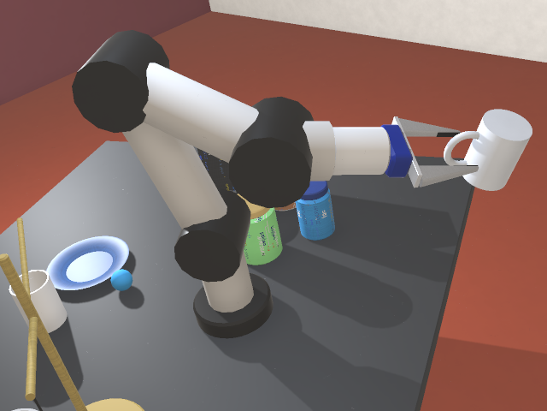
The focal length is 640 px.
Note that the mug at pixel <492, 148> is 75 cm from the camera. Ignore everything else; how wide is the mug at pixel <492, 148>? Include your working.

Distance ≈ 75.0 cm (your figure)
Opposite edges: (462, 132), (517, 161)
Apparent size = sqrt((517 - 462)^2 + (161 - 132)^2) = 62 px
True size = distance * apparent size / focal length = 75.0 * 62 / 640 = 7.3 cm
